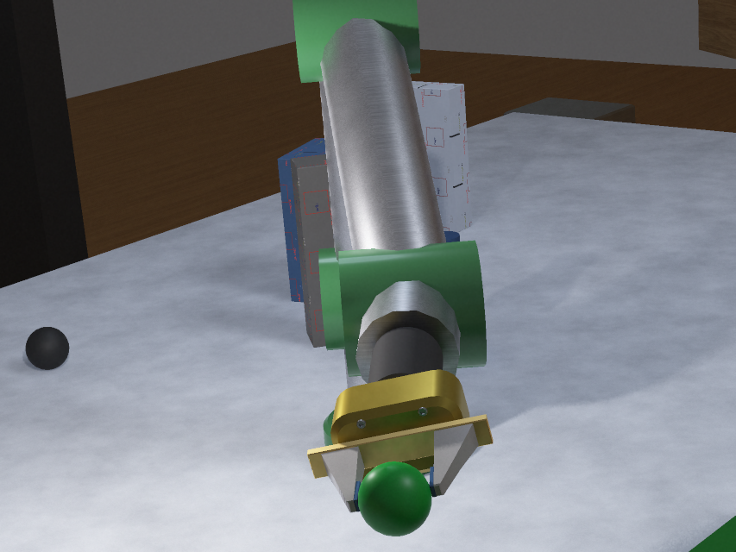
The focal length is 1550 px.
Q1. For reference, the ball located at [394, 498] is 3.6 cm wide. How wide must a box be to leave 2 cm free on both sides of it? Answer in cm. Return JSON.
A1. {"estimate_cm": 7.6}

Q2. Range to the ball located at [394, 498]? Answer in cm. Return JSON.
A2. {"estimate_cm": 76}

